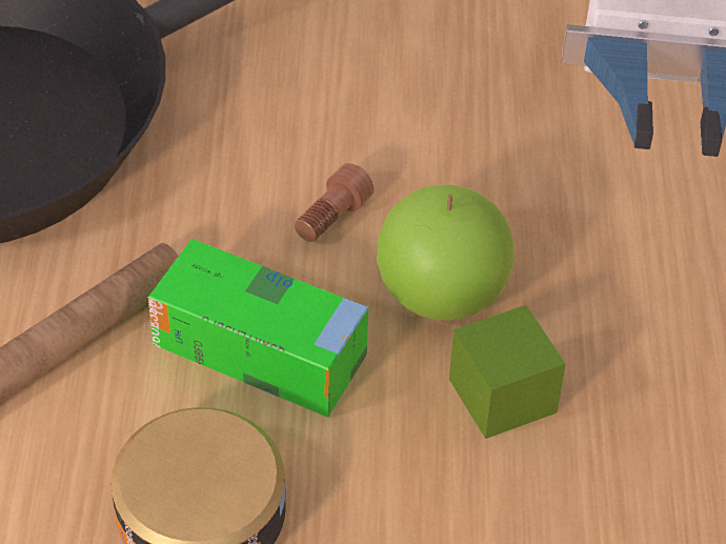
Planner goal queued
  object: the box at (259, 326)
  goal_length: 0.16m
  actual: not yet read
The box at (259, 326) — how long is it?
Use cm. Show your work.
Distance ~ 91.5 cm
Edges: (158, 283), (358, 366)
Apparent size = sqrt((358 - 158)**2 + (366 - 283)**2) = 217 px
Focal length ~ 1730 px
Real size = distance * apparent size / focal length = 91.5 * 217 / 1730 = 11.5 cm
